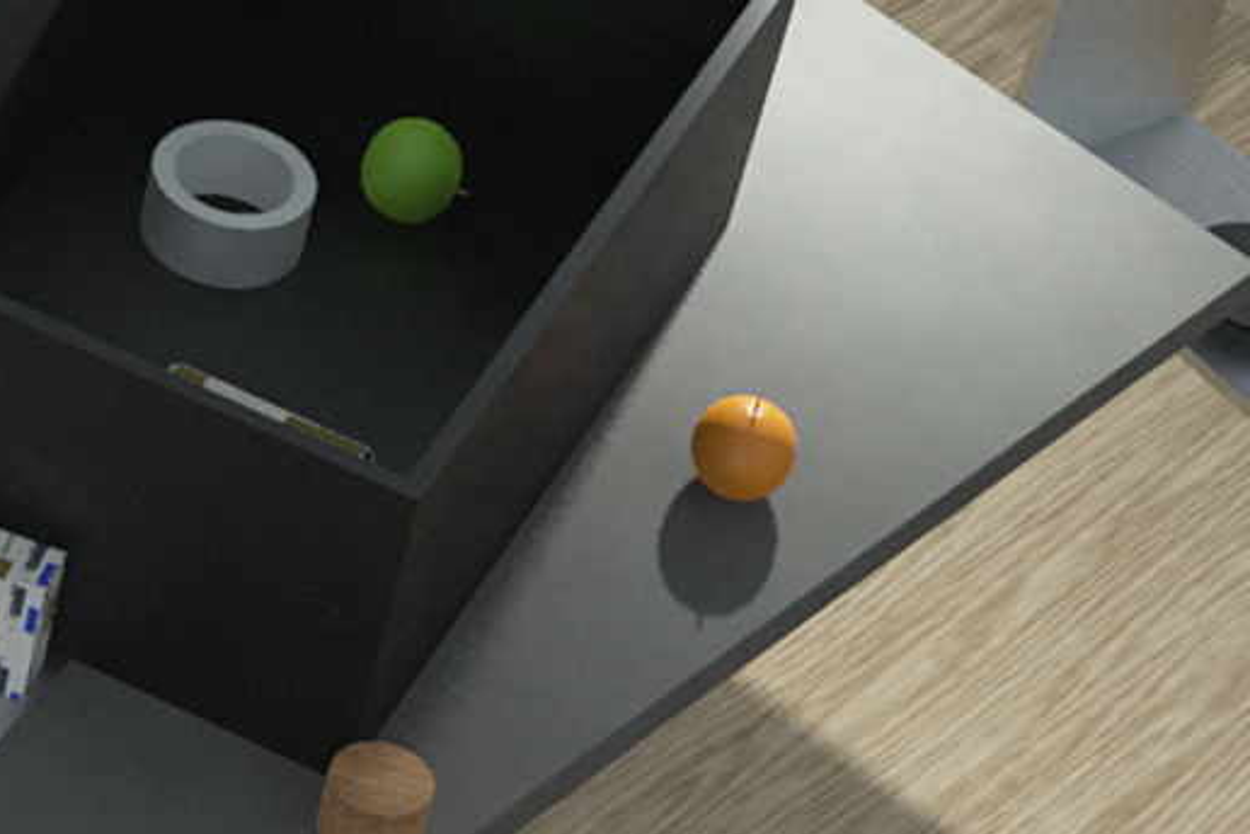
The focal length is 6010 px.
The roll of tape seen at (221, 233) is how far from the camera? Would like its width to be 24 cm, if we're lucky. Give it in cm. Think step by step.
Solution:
Physical span ≈ 9.7 cm
Opposite edges: (149, 187), (305, 222)
Span in the image = √((305 - 149)² + (222 - 187)²) = 160 px
Distance = focal length · physical span / span in the image = 6010 · 9.7 / 160 = 364.4 cm
